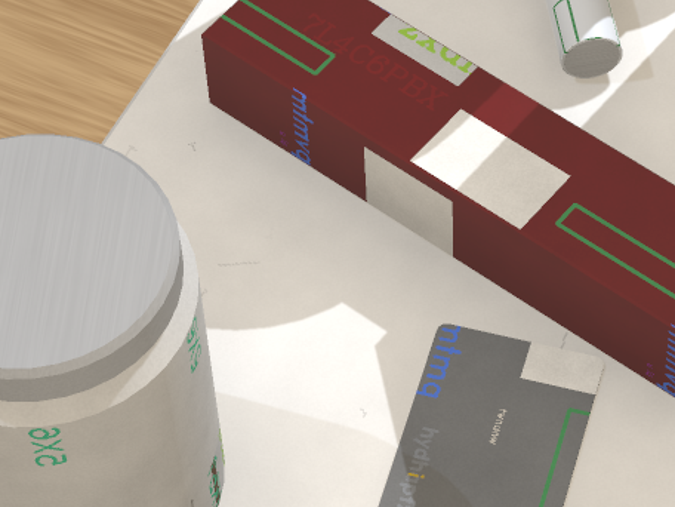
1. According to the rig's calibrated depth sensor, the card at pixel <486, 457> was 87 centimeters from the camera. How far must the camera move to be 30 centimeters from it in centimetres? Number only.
57
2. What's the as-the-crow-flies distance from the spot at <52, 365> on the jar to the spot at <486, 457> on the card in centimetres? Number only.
17
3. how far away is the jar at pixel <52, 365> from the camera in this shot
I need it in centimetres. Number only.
75
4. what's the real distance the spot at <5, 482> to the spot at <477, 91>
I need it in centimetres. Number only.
21
